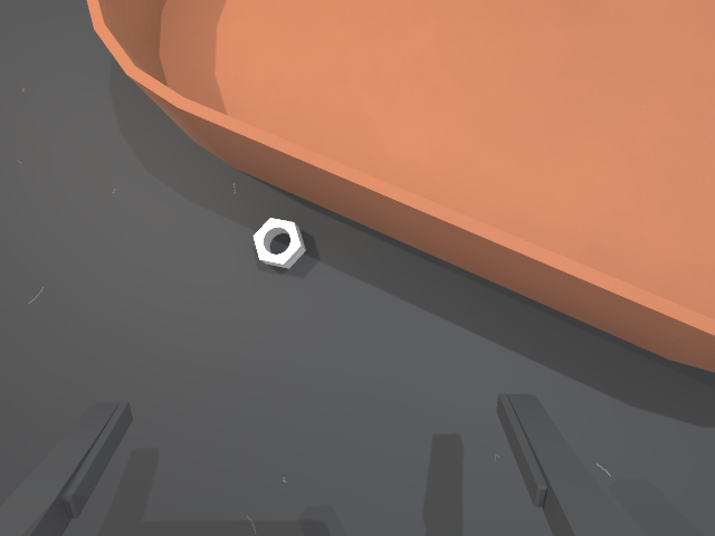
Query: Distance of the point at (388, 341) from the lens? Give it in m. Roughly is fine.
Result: 0.18 m
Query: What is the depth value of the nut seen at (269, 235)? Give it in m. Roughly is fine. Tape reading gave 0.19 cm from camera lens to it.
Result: That 0.19 cm doesn't fit this picture. I'd estimate 0.19 m.
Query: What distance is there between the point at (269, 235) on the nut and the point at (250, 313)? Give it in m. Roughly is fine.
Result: 0.03 m
